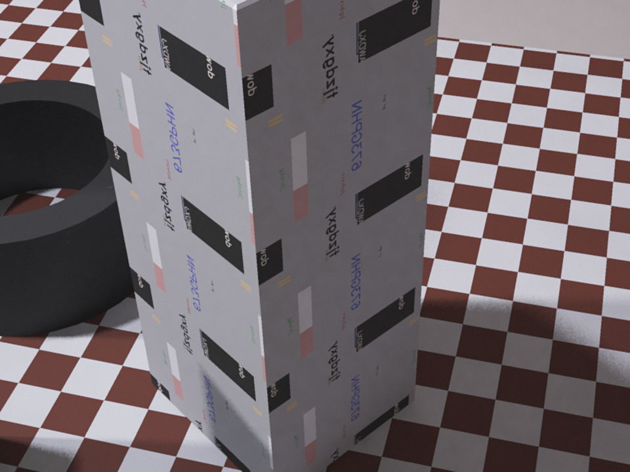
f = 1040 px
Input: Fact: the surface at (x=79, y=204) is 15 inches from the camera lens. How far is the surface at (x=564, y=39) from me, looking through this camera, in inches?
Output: 66.7 inches
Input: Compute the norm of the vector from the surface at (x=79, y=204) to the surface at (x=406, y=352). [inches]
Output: 5.2 inches
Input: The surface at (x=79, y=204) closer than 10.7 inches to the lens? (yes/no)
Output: no
